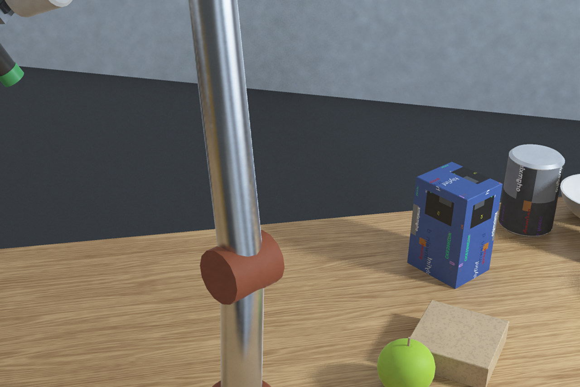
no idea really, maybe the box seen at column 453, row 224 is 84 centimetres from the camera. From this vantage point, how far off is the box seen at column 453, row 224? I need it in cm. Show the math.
Actual size ≈ 10.4 cm
Opposite edges: (412, 218), (494, 231)
Size in pixels = √((494 − 412)² + (231 − 218)²) = 83 px
Focal length ≈ 910 px
Depth = focal length × actual size / size in pixels = 910 × 10.4 / 83 = 114.0 cm
